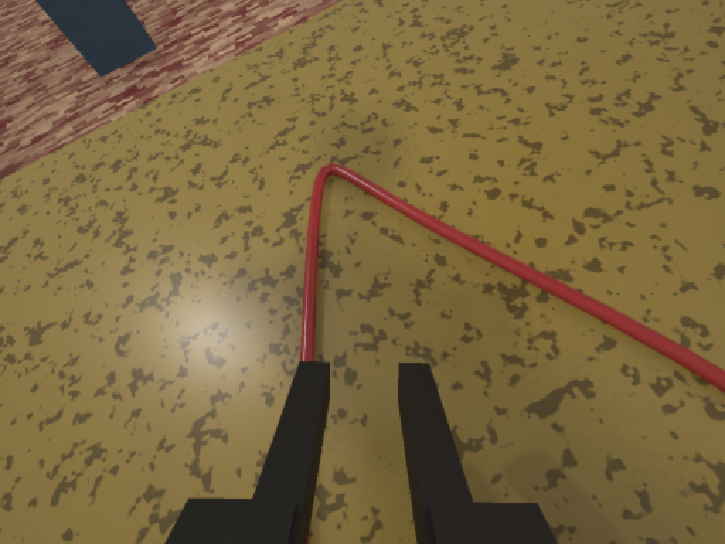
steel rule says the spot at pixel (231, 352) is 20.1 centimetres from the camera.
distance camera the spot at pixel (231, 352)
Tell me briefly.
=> The distance from the camera to the spot at pixel (231, 352) is 20.1 centimetres.
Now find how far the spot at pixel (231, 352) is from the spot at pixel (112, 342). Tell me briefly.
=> Going straight from the spot at pixel (112, 342) to the spot at pixel (231, 352) covers 7.1 centimetres.
